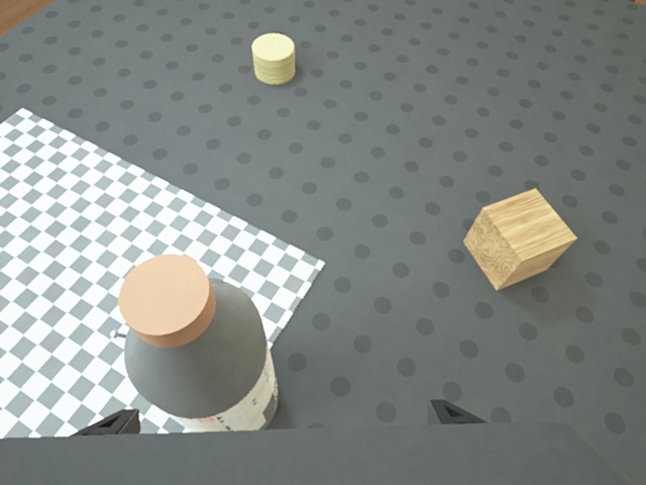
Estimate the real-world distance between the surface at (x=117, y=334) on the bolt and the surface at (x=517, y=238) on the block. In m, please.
Somewhere around 0.28 m.
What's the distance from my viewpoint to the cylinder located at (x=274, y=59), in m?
Looks like 0.42 m.
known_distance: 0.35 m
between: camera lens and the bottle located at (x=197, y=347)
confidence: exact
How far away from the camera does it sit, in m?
From what you told me, 0.35 m.
